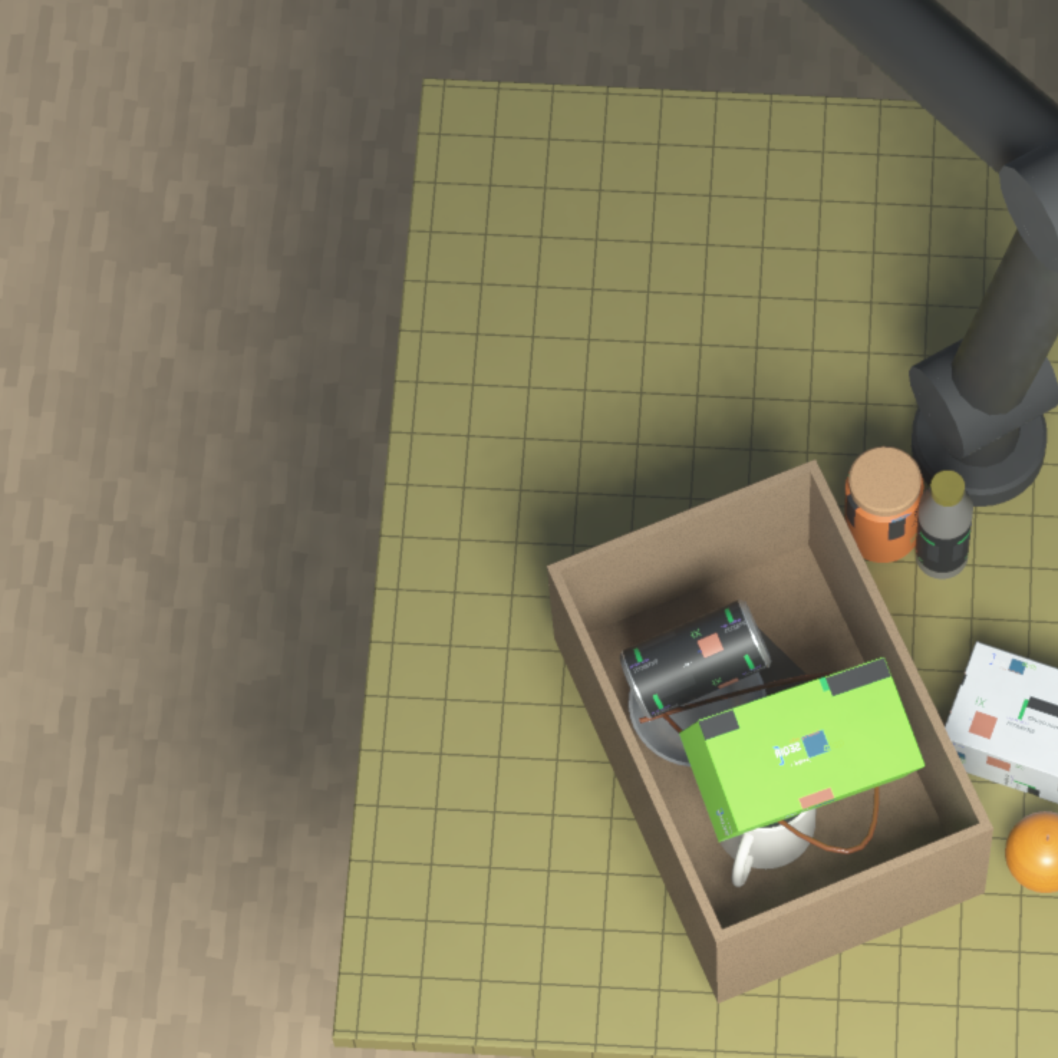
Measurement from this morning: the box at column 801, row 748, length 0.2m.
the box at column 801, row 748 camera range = 4.3m.
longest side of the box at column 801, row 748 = 0.2m.
